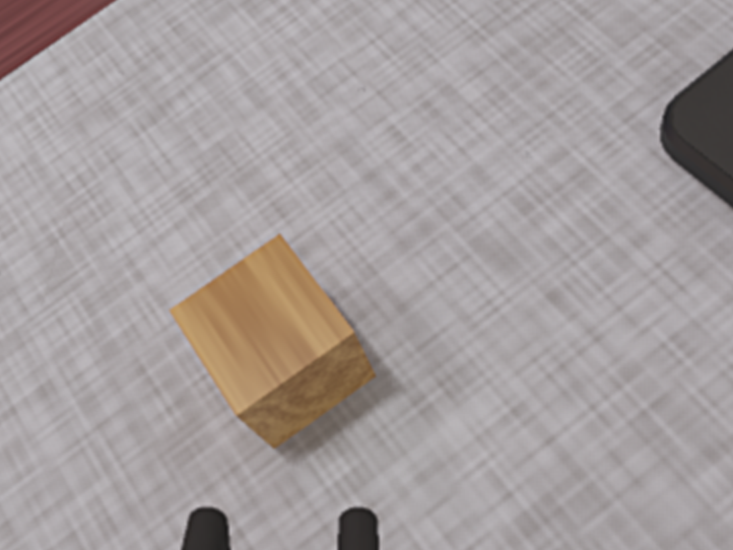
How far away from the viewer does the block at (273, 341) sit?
17.2 cm

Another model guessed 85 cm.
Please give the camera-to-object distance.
17.2 cm

